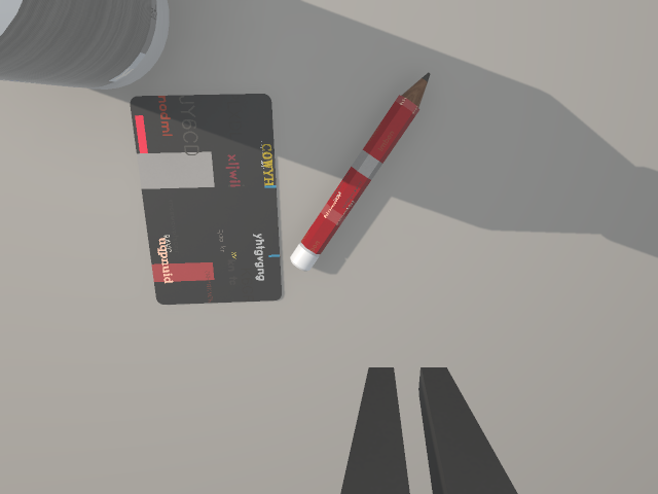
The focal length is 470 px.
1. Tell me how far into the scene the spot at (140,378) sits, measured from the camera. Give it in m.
0.212 m
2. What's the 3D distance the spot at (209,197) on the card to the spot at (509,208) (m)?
0.126 m
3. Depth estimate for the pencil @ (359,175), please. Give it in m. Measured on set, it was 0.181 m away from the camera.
0.181 m
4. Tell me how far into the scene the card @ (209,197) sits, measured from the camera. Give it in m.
0.189 m
